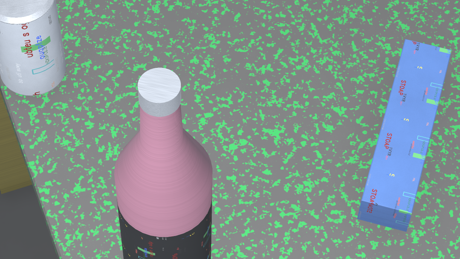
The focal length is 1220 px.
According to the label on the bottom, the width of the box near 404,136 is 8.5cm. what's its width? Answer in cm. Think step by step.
True size ≈ 8.5 cm (as stated)
There's nothing to calculate: the width is 8.5 cm.
